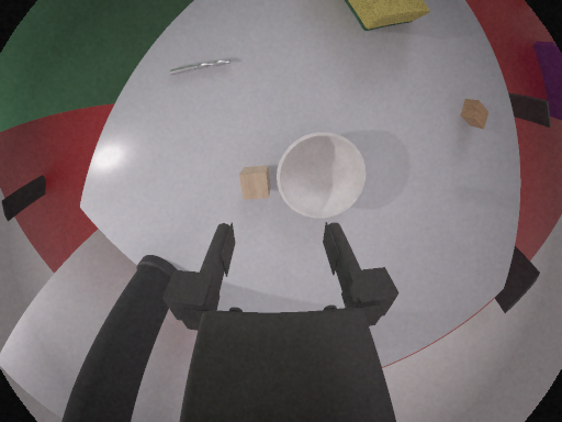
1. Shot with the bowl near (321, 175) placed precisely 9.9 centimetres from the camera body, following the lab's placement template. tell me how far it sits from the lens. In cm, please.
9.9
